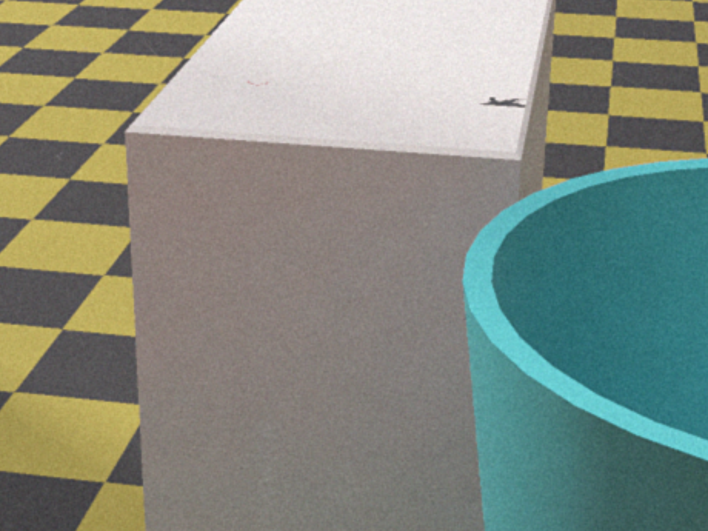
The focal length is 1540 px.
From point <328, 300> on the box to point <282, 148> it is 1 inch.
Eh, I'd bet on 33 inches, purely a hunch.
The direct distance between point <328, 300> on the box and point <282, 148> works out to 1 inch.
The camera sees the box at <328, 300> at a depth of 9 inches.
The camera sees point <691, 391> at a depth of 8 inches.
